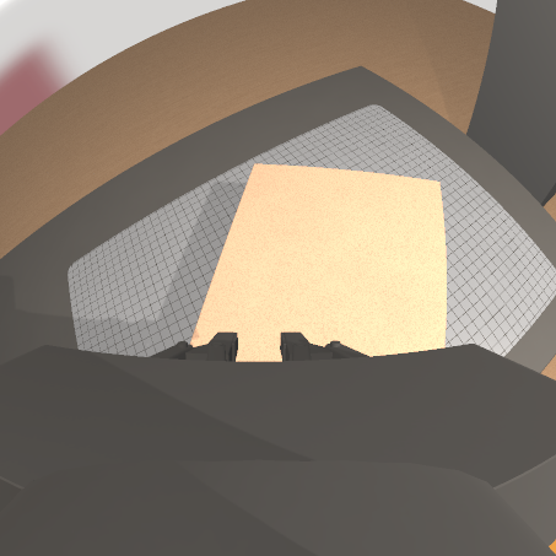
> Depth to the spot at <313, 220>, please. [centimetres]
Looks like 28.8cm.
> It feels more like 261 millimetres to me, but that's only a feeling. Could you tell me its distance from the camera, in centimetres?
I'd estimate 28.8cm.
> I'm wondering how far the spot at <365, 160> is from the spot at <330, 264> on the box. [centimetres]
Looks like 23.2cm.
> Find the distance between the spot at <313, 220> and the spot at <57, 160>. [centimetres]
Around 257.5cm, point to point.
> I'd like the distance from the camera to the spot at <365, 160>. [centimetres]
It's about 41.3cm away.
